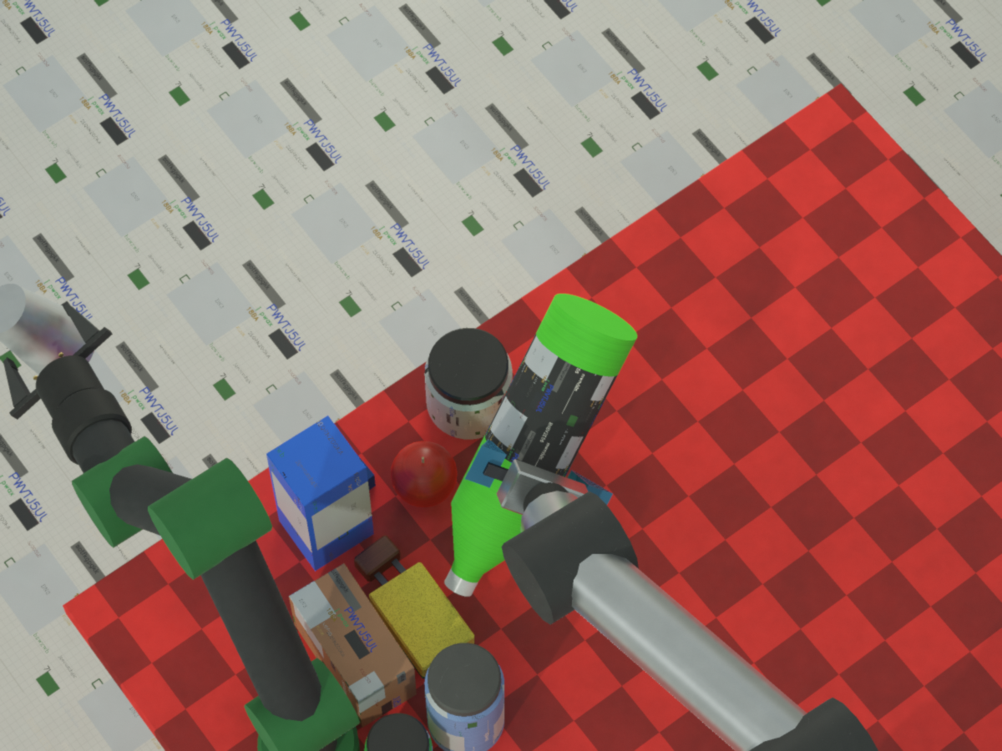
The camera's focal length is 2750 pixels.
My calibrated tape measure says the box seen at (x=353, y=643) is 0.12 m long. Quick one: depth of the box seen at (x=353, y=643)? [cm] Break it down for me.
Physical size: about 12.0 cm (your figure)
Opposite edges: (312, 582), (394, 707)
Size in pixels = sqrt((394 - 312)^2 + (707 - 582)^2) = 149 px
Depth = focal length * physical size / size in pixels = 2750 * 12.0 / 149 = 221.5 cm
